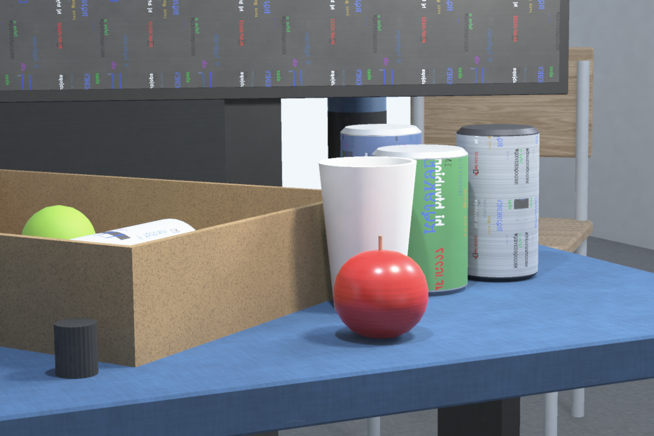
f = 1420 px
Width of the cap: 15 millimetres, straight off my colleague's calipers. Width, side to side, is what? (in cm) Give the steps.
Real size = 1.5 cm (from the question)
No estimate is needed, so the answer is 1.5 cm.
